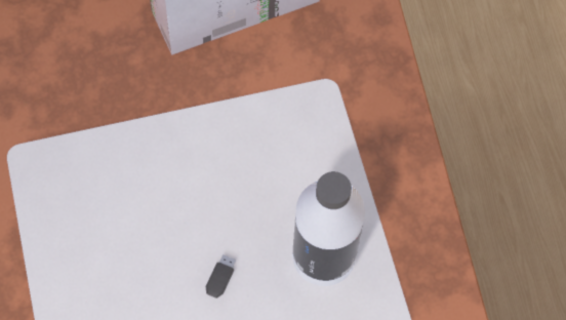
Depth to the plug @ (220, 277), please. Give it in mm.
1158mm
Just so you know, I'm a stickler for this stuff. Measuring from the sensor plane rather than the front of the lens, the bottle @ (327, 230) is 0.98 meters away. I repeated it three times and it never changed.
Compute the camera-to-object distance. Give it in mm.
980mm
